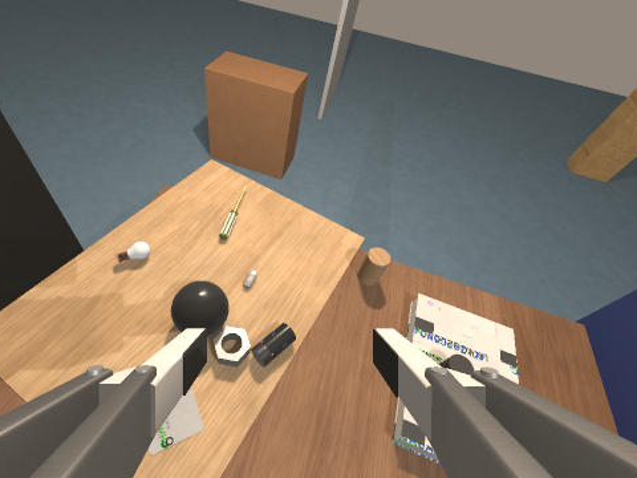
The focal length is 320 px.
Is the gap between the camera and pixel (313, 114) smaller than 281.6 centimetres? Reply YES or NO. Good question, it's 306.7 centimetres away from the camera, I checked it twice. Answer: NO
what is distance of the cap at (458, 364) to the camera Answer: 44.5 centimetres
